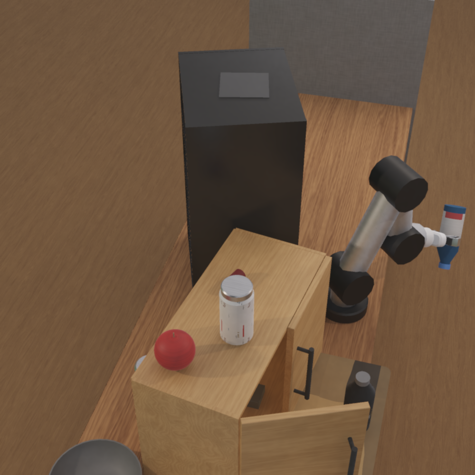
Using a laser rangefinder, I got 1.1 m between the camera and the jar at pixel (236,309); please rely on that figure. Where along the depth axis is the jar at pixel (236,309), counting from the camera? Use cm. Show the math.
Depth = 110.0 cm (from the question)
No estimate is needed, so the answer is 110.0 cm.
